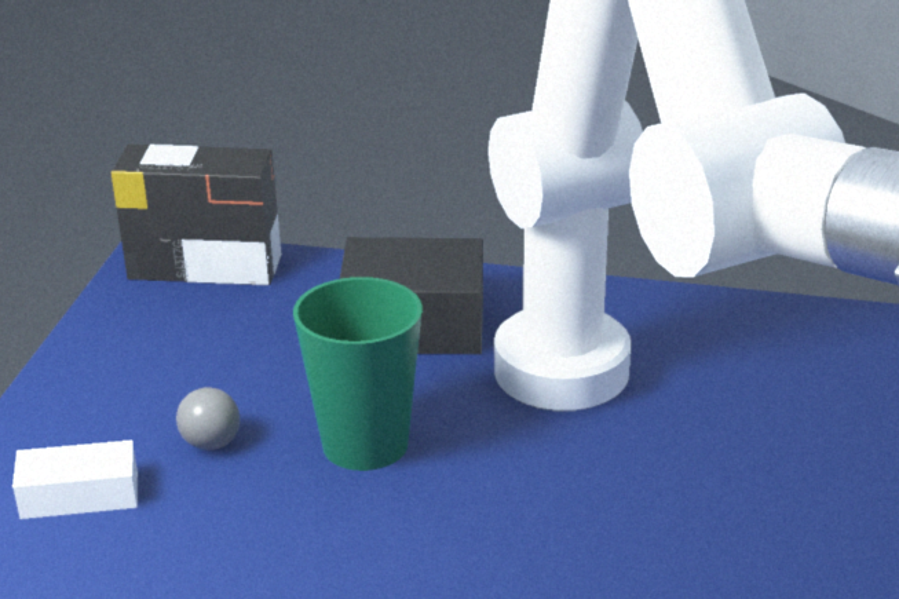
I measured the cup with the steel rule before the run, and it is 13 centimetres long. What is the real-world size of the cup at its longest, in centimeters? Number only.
13
